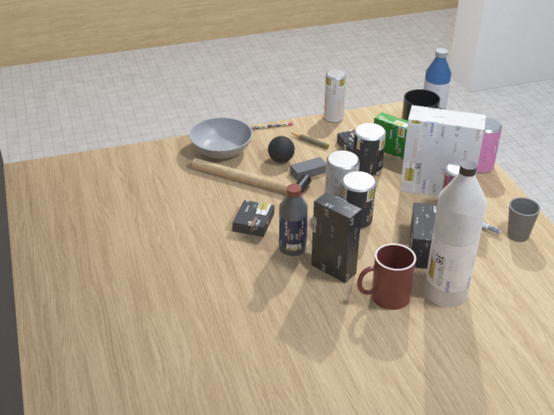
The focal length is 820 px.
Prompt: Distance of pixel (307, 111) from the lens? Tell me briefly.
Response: The camera is separated from pixel (307, 111) by 395 centimeters.

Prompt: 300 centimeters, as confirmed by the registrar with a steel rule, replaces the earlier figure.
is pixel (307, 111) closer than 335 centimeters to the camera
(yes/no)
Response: yes

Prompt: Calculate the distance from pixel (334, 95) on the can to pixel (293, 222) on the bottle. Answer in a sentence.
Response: Measured point to point, pixel (334, 95) on the can and pixel (293, 222) on the bottle are 42 centimeters apart.

